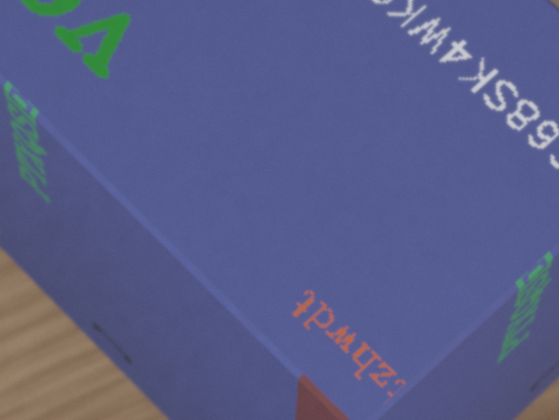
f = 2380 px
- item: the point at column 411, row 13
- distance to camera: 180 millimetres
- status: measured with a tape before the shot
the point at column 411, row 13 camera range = 180 millimetres.
